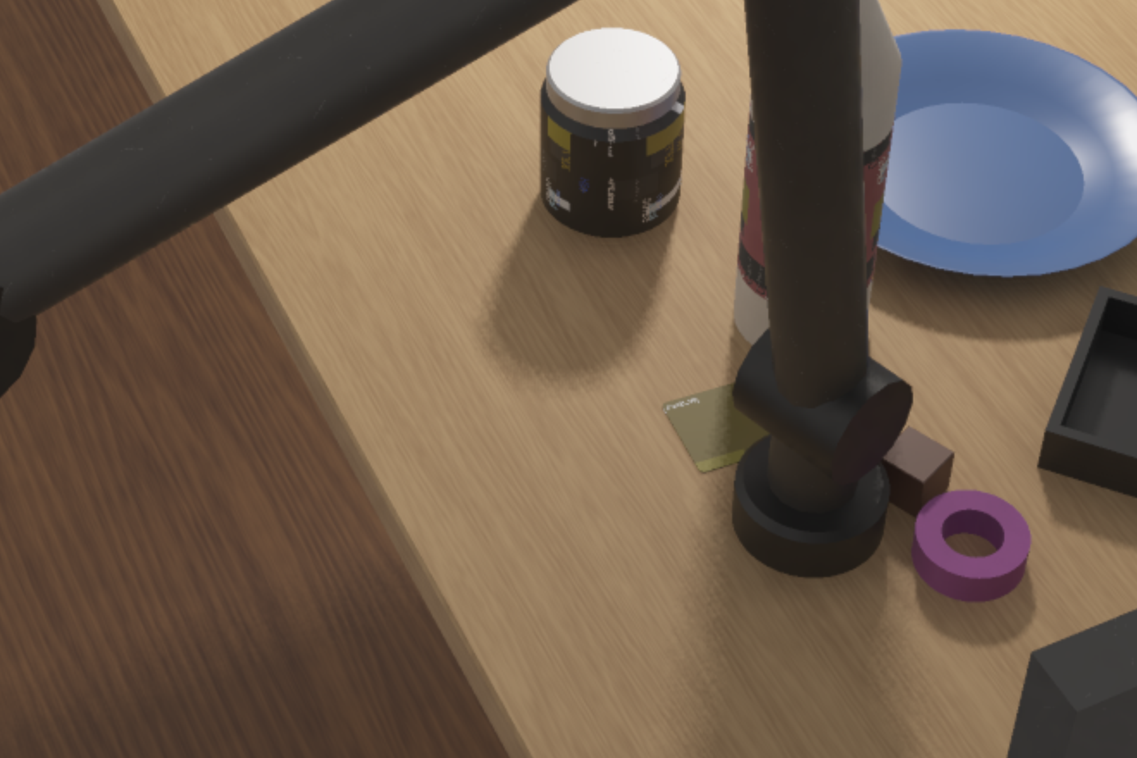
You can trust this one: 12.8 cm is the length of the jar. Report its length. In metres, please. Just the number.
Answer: 0.128
